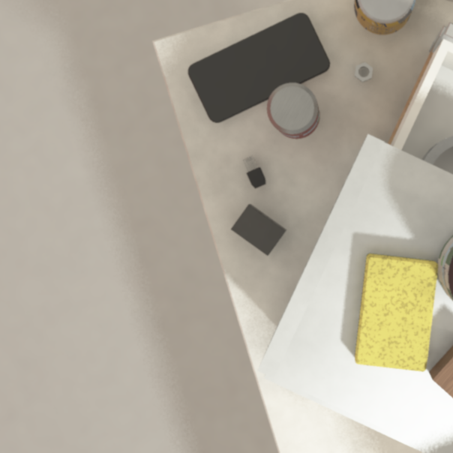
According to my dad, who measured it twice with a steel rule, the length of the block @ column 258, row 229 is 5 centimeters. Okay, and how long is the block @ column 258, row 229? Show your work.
True span = 5.0 cm (from the question)
So the length is 5.0 cm.
